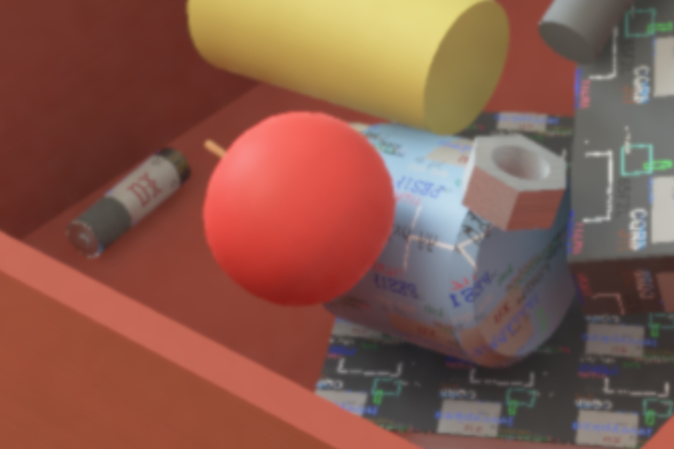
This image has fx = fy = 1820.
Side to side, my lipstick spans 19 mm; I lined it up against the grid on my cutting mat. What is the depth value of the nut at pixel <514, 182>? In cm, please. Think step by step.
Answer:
Actual size: about 3.3 cm
Edges: (468, 169), (560, 198)
Size in the image = sqrt((560 - 468)^2 + (198 - 169)^2) = 96 px
Distance = focal length * actual size / size in the image = 1820 * 3.3 / 96 = 62.6 cm
